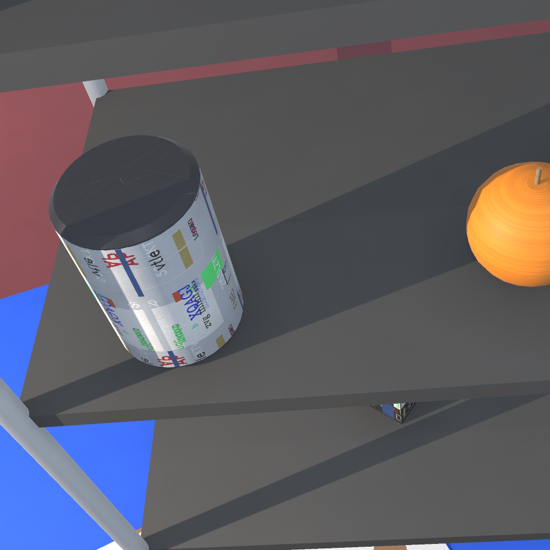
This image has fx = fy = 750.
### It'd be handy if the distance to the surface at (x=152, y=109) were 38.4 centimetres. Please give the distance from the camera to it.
Approx. 56.2 centimetres.

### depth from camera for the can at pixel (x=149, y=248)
Approx. 33.5 centimetres.

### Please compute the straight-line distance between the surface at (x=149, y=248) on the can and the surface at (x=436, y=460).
Approx. 35 centimetres.

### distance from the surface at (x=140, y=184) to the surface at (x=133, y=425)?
Approx. 37.4 centimetres.

